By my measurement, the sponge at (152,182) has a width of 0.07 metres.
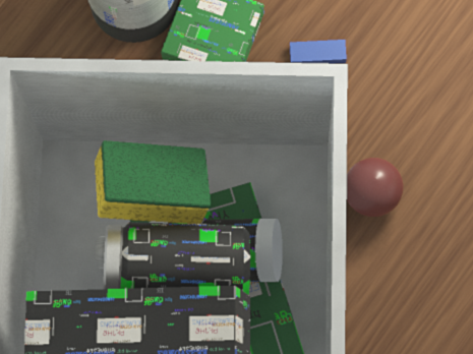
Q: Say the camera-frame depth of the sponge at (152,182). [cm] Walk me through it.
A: Actual span = 7.0 cm (your figure)
Opposite edges: (150, 220), (154, 145)
Apparent span = √((154 − 150)² + (220 − 145)²) = 75 px
Focal length ≈ 1780 px
Depth = focal length × actual span / apparent span = 1780 × 7.0 / 75 = 166.1 cm
